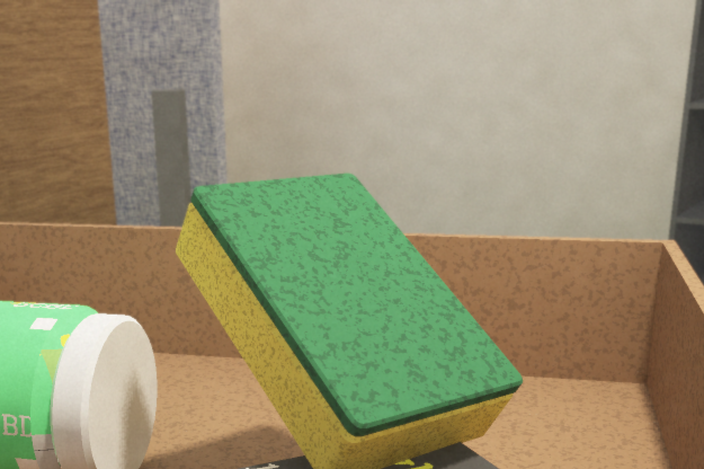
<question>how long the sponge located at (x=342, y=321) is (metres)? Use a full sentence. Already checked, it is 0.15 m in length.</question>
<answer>The longest visible dimension of the sponge located at (x=342, y=321) is 0.15 m.</answer>
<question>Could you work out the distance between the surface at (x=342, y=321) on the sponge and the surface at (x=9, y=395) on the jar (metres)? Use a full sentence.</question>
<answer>In the real scene, the surface at (x=342, y=321) on the sponge and the surface at (x=9, y=395) on the jar are separated by 0.16 m, point to point.</answer>
